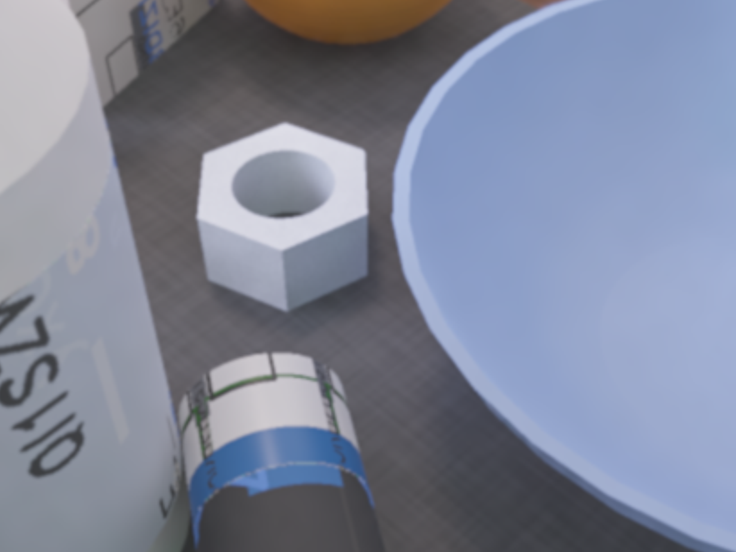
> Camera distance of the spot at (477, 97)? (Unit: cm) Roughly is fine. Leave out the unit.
25
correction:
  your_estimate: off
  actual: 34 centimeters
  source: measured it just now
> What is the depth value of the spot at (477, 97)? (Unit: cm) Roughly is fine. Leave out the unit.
34
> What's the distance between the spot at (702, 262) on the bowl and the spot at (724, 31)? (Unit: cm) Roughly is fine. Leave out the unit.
8
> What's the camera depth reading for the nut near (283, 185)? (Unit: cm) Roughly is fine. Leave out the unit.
38
